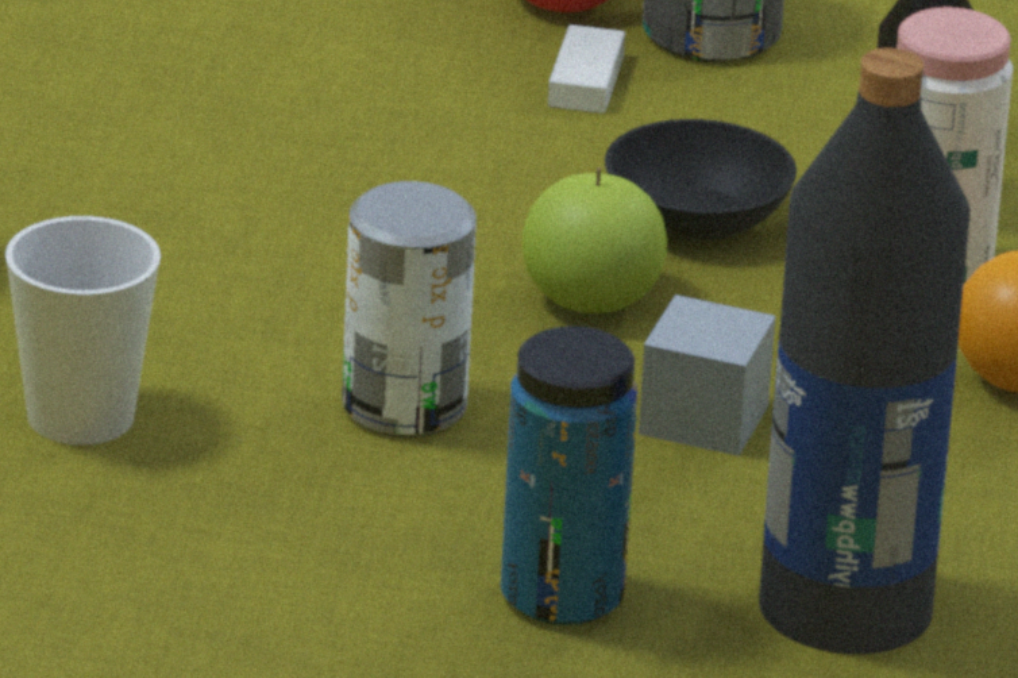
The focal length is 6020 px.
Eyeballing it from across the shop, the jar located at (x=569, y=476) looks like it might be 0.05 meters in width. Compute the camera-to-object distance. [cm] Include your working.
Physical size ~ 6.2 cm
Edge pixels: (506, 472), (631, 479)
Size in pixels = sqrt((631 - 506)**2 + (479 - 472)**2) = 125 px
Distance from the camera = focal length * physical size / size in pixels = 6020 * 6.2 / 125 = 298.6 cm
